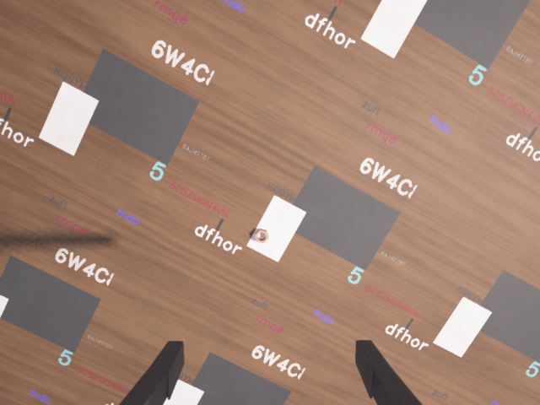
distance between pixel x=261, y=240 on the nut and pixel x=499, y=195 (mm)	244
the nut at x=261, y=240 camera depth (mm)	353
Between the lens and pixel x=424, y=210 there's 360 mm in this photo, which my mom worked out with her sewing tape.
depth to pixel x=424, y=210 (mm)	360
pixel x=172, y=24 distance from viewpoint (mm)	329
